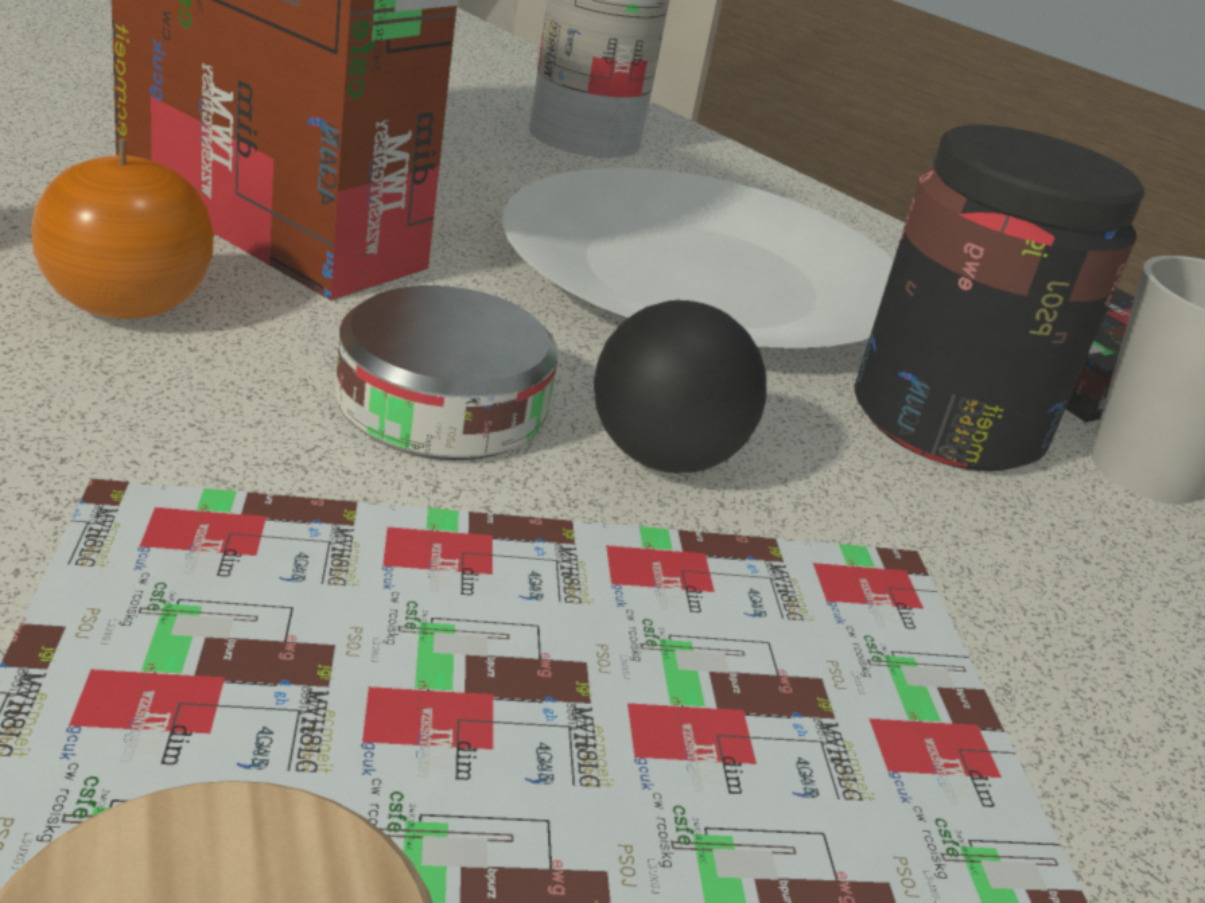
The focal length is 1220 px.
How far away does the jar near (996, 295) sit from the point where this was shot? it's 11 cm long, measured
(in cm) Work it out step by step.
Physical size ≈ 11.0 cm (from the question)
Opposite edges: (942, 463), (1051, 138)
Size in the image = √((1051 − 942)² + (463 − 138)²) = 343 px
Distance from the camera = focal length × physical size ÷ size in the image = 1220 × 11.0 ÷ 343 = 39.1 cm
